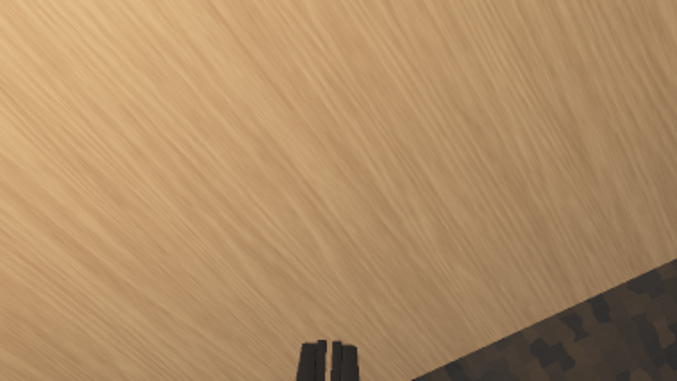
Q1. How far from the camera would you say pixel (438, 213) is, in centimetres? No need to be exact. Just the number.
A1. 62

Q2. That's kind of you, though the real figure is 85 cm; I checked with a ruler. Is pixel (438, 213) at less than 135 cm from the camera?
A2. yes

